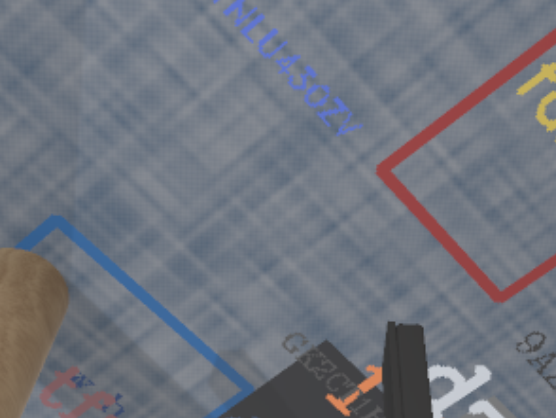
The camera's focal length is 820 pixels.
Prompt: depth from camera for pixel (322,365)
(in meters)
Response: 0.202 m.

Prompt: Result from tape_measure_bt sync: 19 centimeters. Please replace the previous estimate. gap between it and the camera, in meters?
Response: 0.19 m.

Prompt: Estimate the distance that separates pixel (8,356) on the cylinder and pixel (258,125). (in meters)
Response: 0.062 m.

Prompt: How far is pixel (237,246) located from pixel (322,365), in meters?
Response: 0.036 m.

